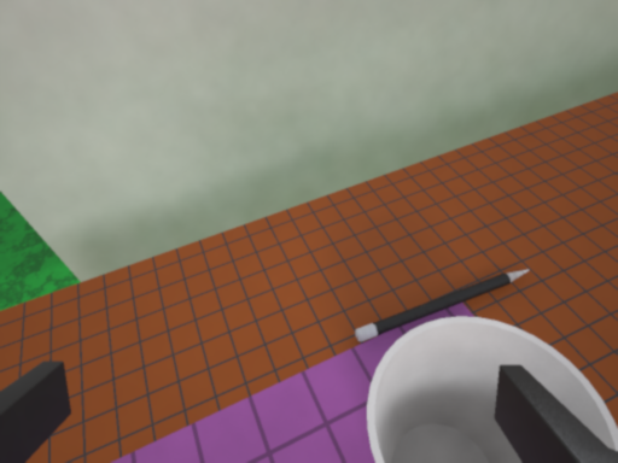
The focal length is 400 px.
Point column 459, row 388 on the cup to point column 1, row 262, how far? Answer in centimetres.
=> 195.5 cm
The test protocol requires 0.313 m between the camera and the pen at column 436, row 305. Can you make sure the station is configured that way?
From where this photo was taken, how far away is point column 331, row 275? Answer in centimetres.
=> 33.3 cm
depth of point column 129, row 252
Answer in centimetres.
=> 68.7 cm
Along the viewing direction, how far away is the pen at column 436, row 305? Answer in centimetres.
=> 29.6 cm
